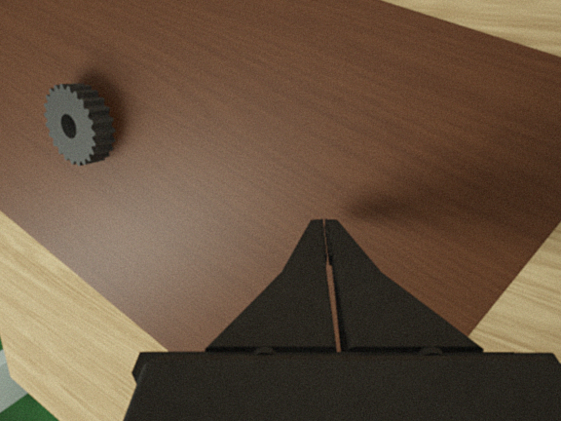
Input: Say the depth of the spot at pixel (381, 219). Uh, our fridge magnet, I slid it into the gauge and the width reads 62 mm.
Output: 128 mm
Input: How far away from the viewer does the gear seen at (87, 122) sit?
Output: 176 mm
